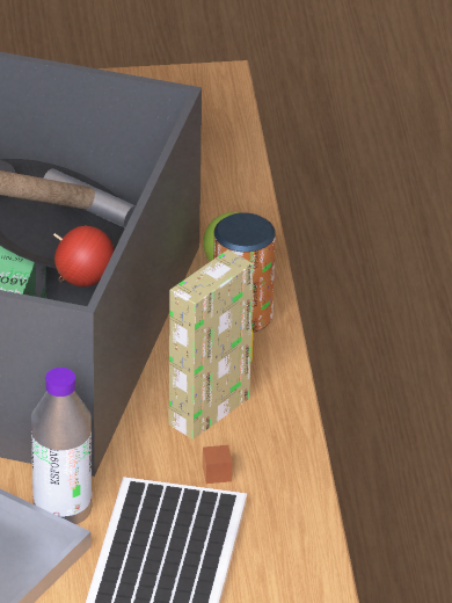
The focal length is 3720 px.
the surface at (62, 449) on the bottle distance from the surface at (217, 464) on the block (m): 0.2
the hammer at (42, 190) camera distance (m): 3.9
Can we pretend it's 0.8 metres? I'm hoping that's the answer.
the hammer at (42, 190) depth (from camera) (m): 3.9
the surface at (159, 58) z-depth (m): 5.6
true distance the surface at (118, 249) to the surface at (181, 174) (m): 0.2
